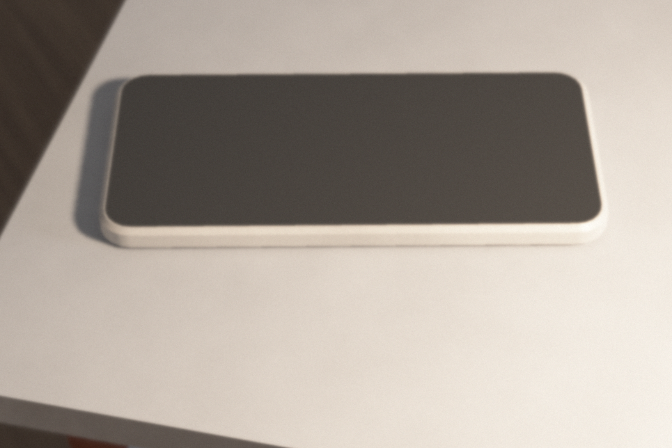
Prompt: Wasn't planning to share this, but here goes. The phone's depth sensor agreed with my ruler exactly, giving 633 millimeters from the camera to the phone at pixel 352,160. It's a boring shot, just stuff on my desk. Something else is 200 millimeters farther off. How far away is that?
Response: 833 millimeters

